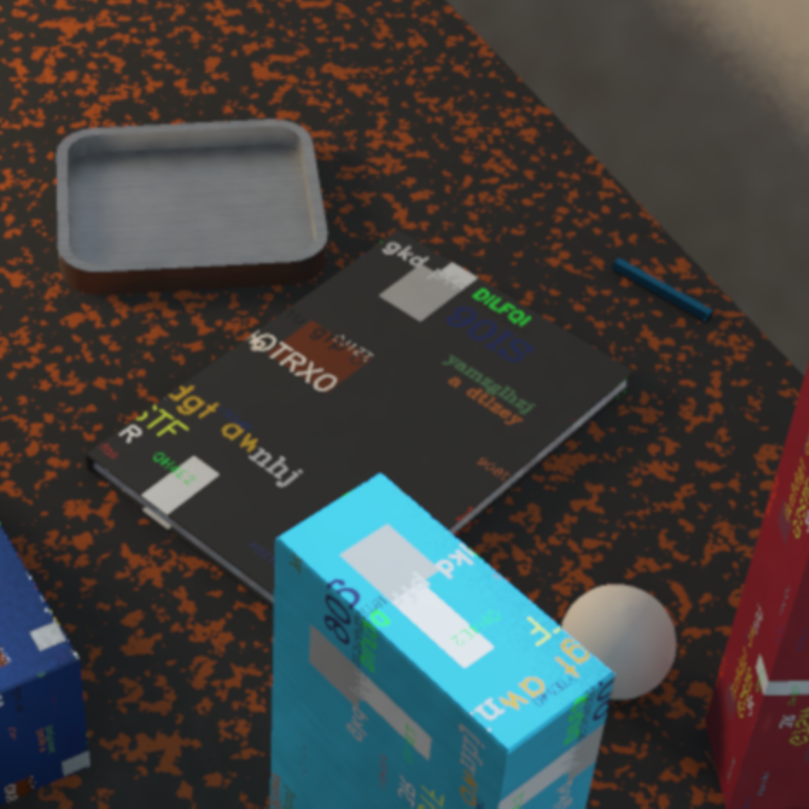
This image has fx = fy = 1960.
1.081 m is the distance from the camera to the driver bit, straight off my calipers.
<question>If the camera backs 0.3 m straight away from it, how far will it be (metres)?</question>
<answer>1.381 m</answer>
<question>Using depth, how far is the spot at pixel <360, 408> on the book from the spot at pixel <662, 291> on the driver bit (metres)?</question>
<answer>0.197 m</answer>
